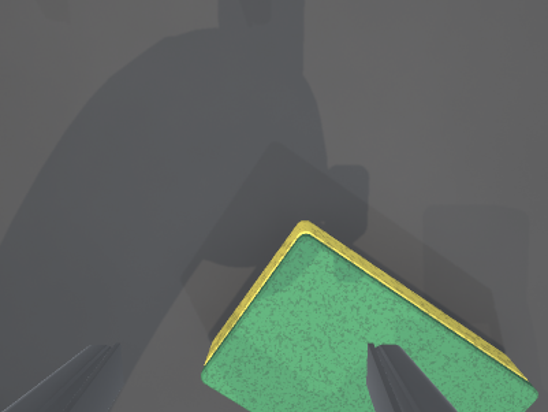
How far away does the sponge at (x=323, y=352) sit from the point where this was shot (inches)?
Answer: 6.3 in
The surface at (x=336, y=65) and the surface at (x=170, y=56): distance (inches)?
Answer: 2.5 in
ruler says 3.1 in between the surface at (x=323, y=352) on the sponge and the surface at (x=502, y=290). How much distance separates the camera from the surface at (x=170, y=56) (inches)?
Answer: 6.3 in
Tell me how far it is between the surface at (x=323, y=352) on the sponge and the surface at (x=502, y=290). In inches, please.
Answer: 3.1 in
